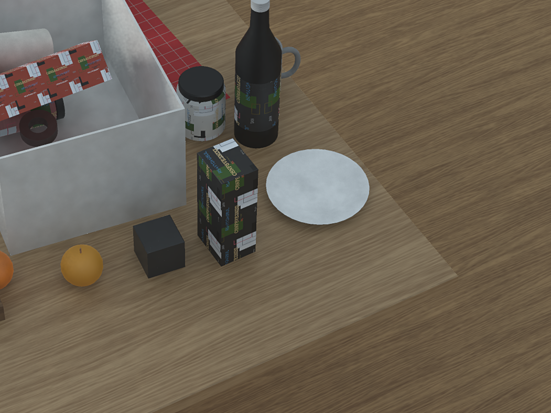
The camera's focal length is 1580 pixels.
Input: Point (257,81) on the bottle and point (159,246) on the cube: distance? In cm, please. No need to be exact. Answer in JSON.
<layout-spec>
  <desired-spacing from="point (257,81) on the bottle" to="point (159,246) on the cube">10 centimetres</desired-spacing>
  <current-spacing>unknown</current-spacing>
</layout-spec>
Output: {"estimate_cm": 33}
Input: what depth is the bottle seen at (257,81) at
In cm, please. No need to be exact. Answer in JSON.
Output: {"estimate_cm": 257}
